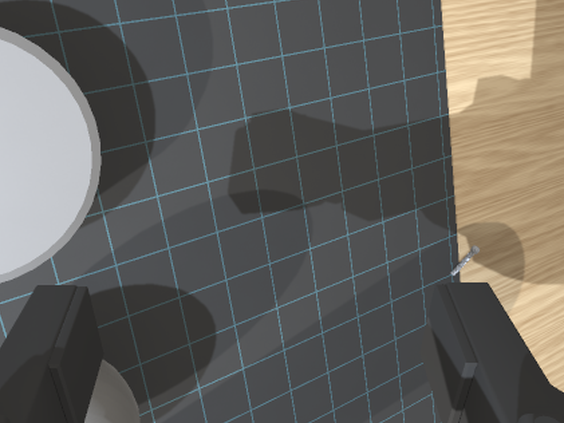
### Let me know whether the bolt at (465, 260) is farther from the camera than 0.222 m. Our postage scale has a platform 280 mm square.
yes

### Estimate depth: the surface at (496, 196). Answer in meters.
0.351 m

